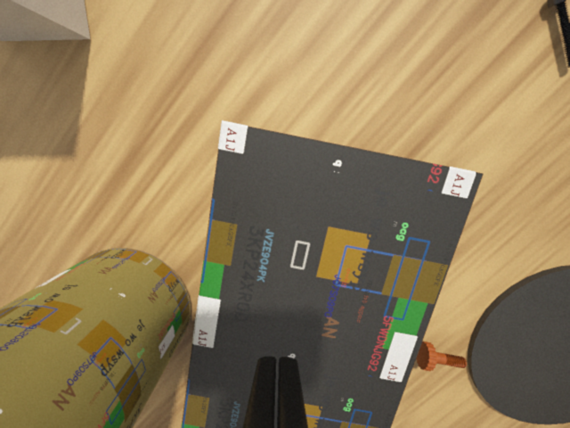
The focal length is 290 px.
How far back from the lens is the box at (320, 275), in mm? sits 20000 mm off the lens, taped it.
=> Roughly 133 mm. The 20000 mm figure must have the wrong number or unit.
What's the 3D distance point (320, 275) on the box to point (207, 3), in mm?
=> Approx. 128 mm
